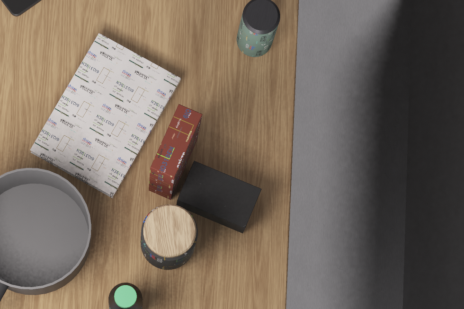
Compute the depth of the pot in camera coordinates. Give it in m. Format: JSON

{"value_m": 2.36}

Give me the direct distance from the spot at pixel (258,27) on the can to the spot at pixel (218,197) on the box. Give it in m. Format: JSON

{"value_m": 0.25}

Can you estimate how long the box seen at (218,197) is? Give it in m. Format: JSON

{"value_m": 0.1}

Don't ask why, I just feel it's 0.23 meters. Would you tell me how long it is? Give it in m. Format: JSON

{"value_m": 0.1}

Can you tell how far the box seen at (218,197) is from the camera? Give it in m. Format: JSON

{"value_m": 2.33}

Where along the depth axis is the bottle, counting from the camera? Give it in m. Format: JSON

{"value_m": 2.23}

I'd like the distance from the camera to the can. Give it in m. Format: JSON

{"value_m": 2.29}

